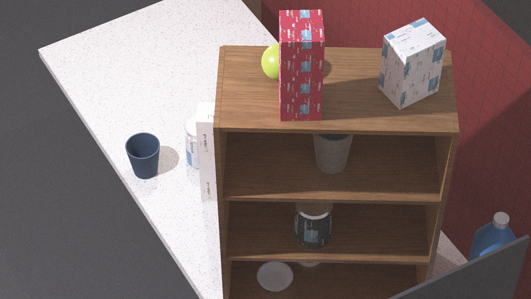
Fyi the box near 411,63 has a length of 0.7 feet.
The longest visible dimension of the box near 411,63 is 0.7 feet.
